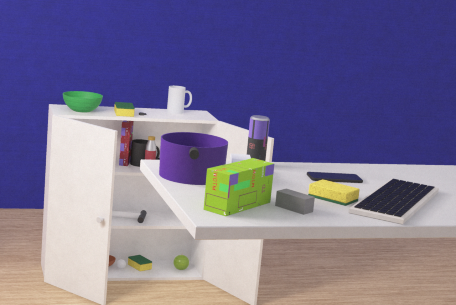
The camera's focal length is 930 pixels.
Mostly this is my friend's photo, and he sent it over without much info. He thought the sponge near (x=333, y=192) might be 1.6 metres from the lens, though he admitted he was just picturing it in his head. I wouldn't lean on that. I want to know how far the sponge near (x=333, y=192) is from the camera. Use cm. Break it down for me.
Real size ≈ 12.1 cm
Edge pixels: (309, 186), (358, 198)
Size in the image = √((358 - 309)² + (198 - 186)²) = 50 px
Distance from the camera = focal length × real size / size in the image = 930 × 12.1 / 50 = 225.1 cm
